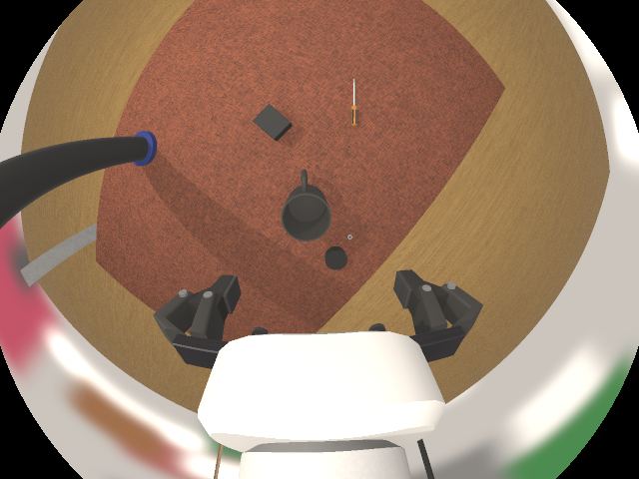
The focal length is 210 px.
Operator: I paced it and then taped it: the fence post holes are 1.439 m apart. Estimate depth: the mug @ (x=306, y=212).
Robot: 0.45 m
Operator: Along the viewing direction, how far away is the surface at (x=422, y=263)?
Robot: 1.351 m
